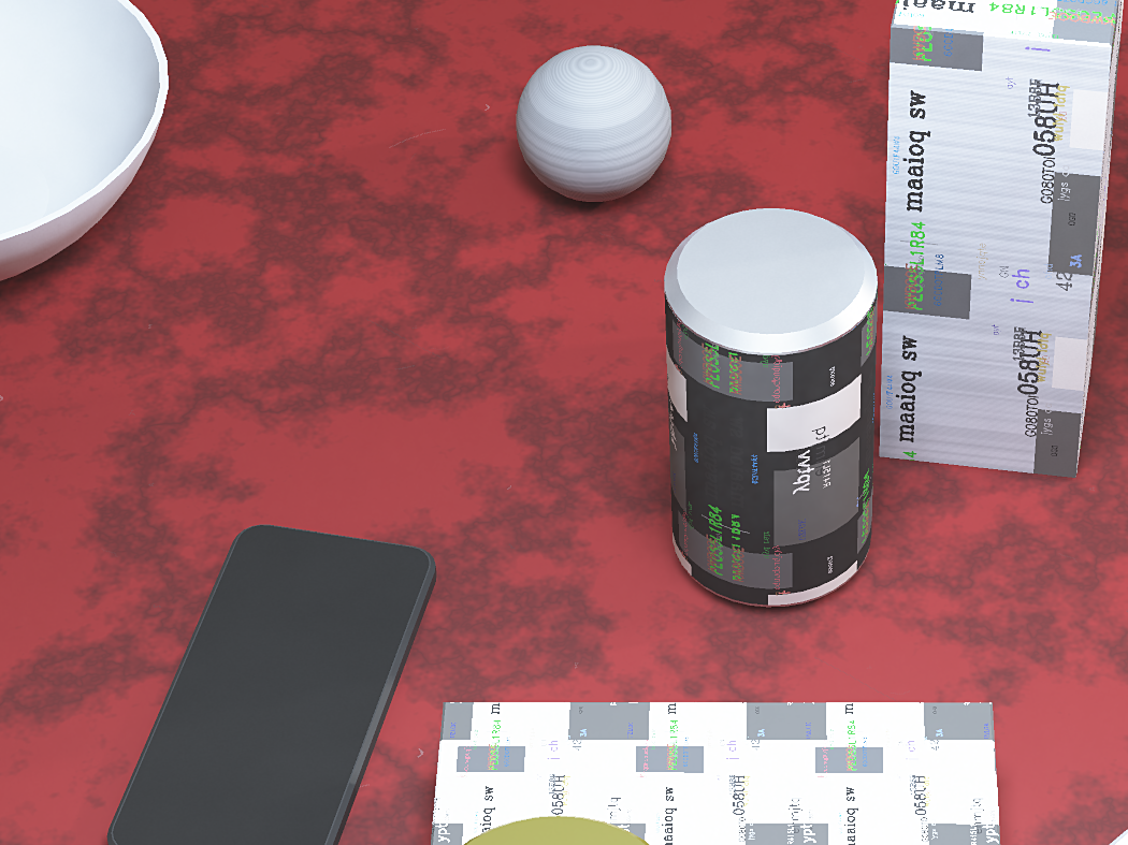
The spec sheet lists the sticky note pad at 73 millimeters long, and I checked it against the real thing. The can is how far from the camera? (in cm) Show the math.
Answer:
True size ≈ 13.2 cm
Edge pixels: (770, 208), (770, 606)
Apparent size = 606 - 208 = 398 px
Focal length ≈ 3530 px
Distance = focal length * true size / apparent size = 3530 * 13.2 / 398 = 117.1 cm
